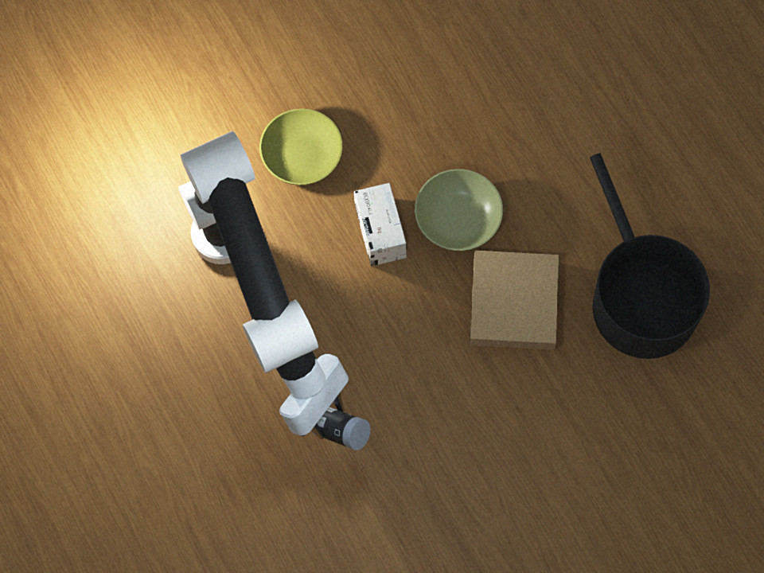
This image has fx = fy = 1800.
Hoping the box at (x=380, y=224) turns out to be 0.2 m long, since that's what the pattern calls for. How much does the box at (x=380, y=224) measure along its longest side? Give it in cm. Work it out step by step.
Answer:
Distance from the camera ≈ 330.4 cm
Edge pixels: (370, 187), (390, 261)
Apparent span = √((390 − 370)² + (261 − 187)²) = 77 px
Actual span = distance from the camera × apparent span ÷ focal length = 330.4 × 77 ÷ 1800 = 14.1 cm
